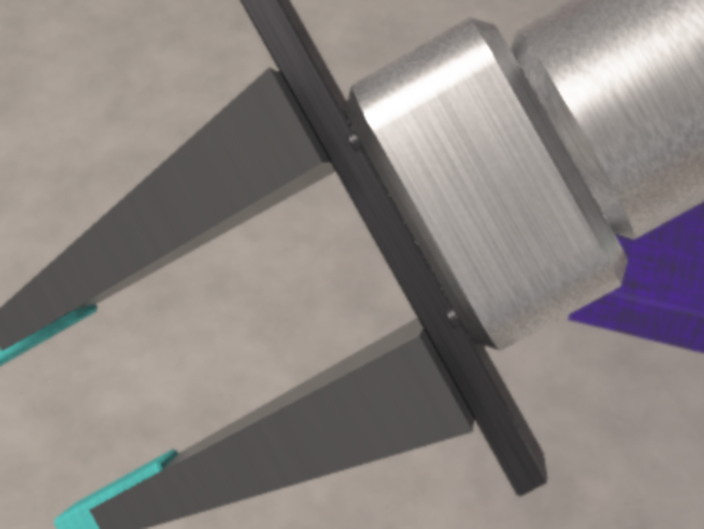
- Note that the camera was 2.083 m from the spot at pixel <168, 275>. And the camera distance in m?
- 2.083 m
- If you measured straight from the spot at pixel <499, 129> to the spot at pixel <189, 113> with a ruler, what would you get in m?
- Approximately 2.041 m
